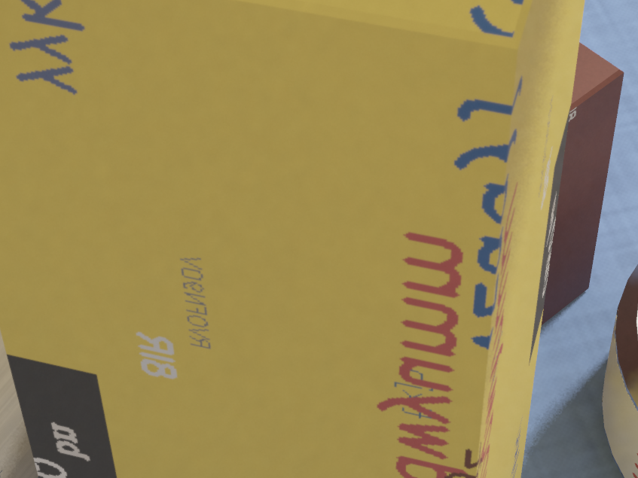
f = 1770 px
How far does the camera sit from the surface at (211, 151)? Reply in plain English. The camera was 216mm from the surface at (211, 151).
The answer is 216mm.

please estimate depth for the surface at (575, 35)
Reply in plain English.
Depth: 272mm.

